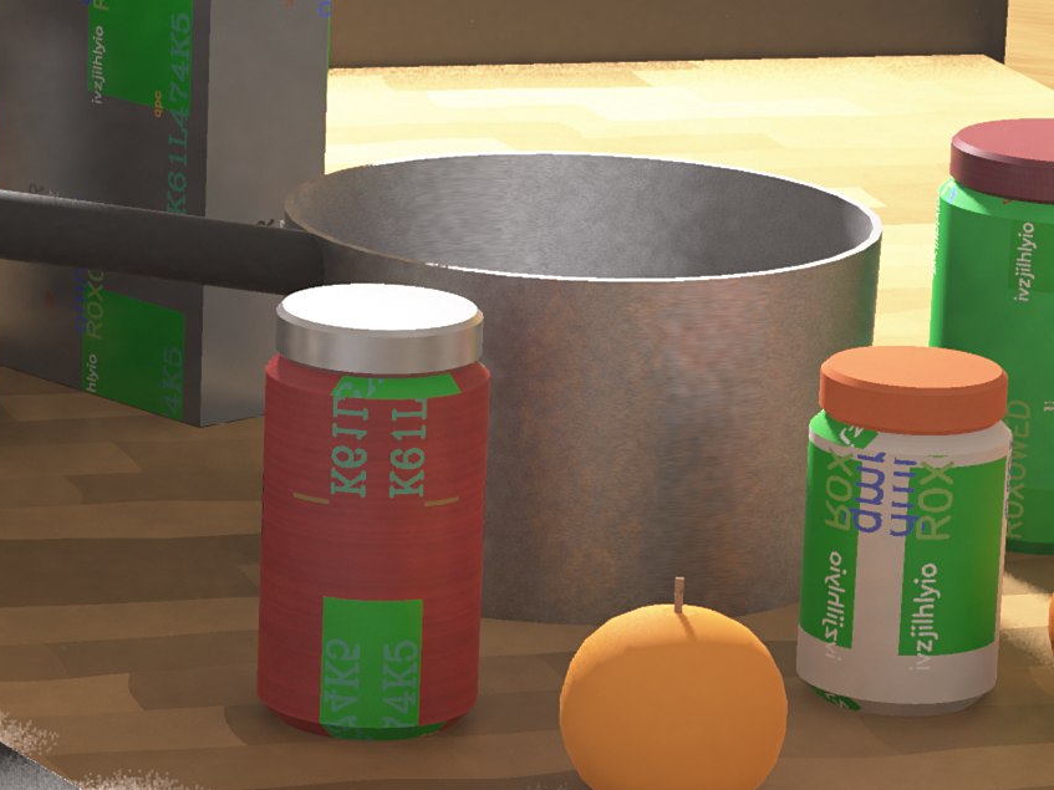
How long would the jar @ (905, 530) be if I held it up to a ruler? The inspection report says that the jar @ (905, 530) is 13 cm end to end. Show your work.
True span = 13.0 cm (given)
Answer: 13.0 cm
